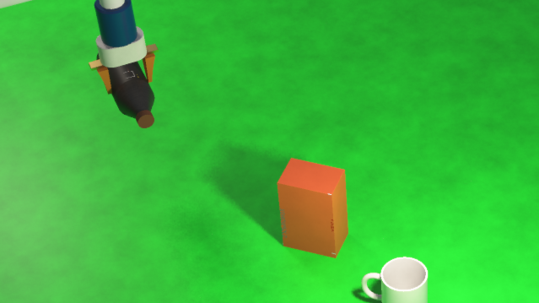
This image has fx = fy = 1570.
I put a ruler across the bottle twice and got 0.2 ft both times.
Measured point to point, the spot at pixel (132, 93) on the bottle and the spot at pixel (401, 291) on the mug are 1.8 ft apart.
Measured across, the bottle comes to 0.2 ft.
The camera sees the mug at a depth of 8.1 ft.
